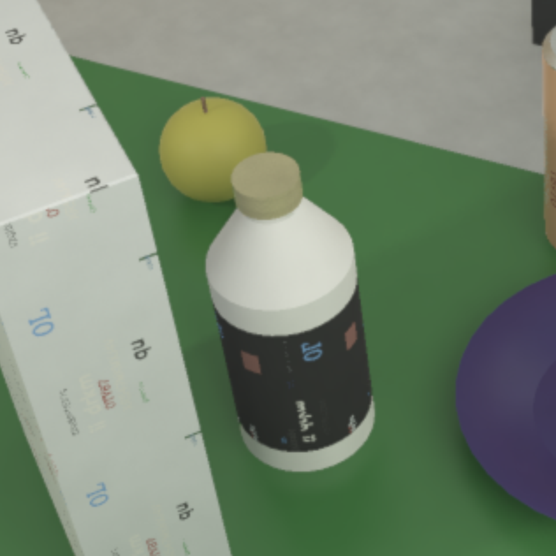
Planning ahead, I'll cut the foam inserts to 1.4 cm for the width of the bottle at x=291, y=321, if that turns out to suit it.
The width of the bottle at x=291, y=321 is 6.6 cm.
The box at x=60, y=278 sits 53.9 cm from the camera.
